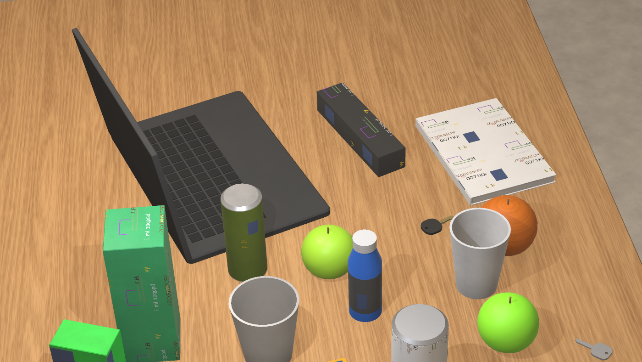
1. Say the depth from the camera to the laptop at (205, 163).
1.95 metres
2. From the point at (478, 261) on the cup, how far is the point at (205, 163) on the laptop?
0.47 metres
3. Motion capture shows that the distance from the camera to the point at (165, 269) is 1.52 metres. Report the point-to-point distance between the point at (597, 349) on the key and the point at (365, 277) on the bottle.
0.29 metres
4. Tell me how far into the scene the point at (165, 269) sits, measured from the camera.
1.52 metres
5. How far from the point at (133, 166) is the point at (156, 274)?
0.35 metres
